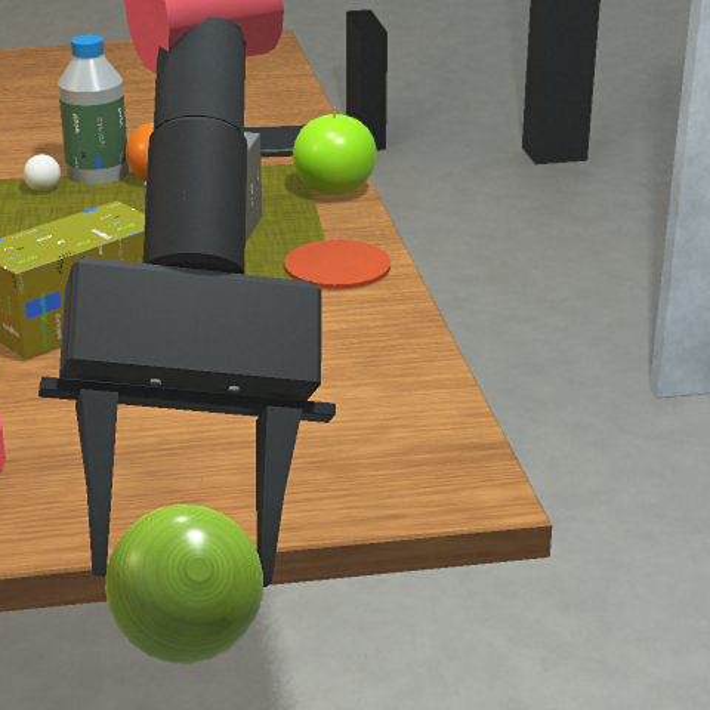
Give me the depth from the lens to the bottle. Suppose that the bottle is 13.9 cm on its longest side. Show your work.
Real size = 13.9 cm, as given
Edges: (86, 35), (98, 183)
Size in the image = √((98 - 86)² + (183 - 35)²) = 148 px
Focal length ≈ 1530 px
Depth = focal length × real size / size in the image = 1530 × 13.9 / 148 = 143.7 cm
